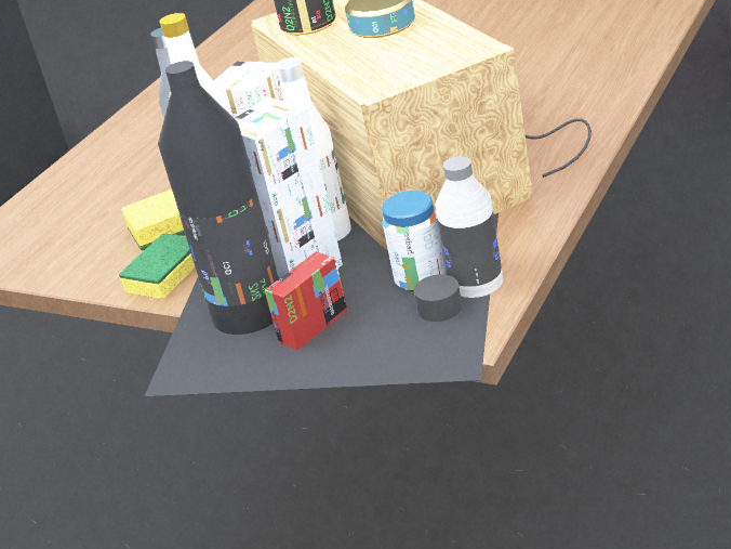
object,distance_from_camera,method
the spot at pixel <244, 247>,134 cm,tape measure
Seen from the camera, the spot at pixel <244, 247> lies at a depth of 134 cm.
